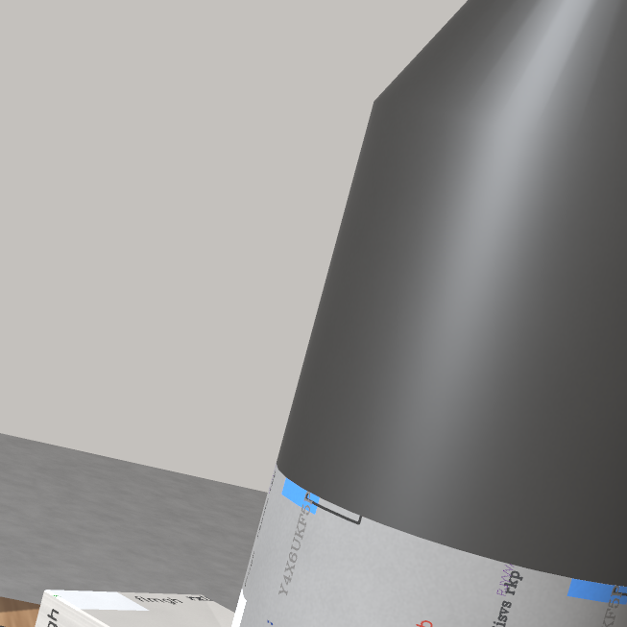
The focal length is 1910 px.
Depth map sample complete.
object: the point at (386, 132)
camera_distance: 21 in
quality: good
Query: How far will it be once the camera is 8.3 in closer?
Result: 12.7 in.
